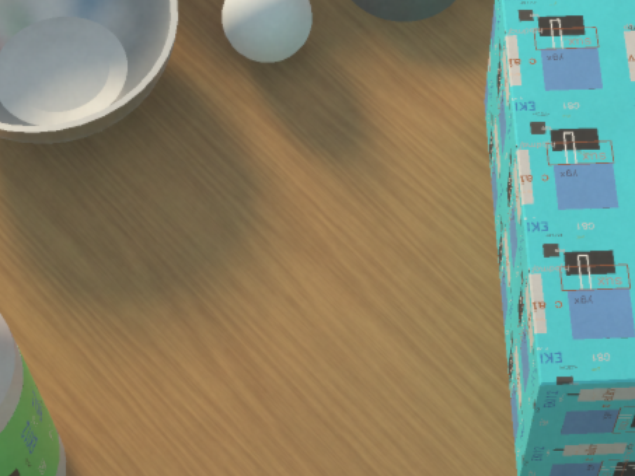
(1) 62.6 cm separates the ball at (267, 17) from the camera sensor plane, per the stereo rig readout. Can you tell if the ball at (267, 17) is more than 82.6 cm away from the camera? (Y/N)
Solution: N
